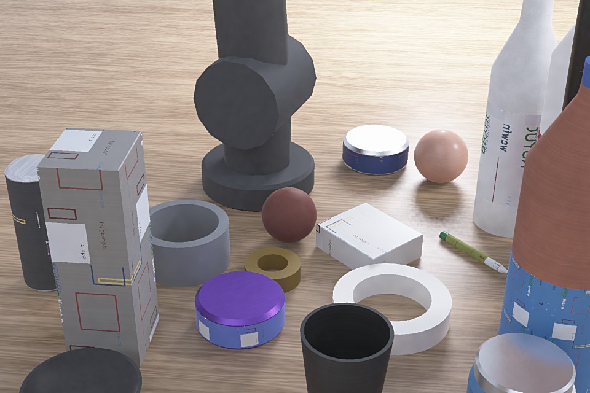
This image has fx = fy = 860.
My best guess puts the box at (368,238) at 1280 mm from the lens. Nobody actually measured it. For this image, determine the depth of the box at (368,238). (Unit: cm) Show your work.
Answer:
Real size ≈ 9.8 cm
Endpoints: (329, 219), (407, 263)
Size in the image = sqrt((407 - 329)^2 + (263 - 219)^2) = 90 px
Distance from the camera = focal length * real size / size in the image = 860 * 9.8 / 90 = 93.6 cm
